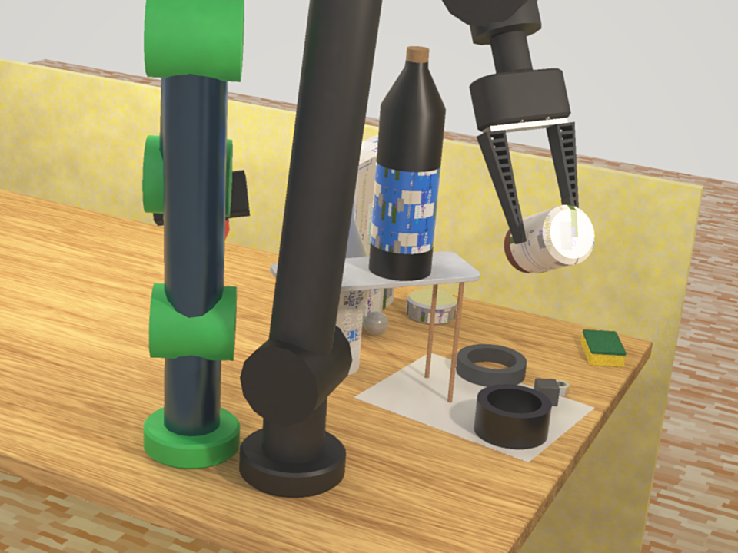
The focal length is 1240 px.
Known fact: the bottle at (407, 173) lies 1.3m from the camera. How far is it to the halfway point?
0.65m
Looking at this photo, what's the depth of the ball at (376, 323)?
1.58m
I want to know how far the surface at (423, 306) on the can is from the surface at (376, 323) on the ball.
0.08m
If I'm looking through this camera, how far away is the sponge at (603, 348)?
1.56m
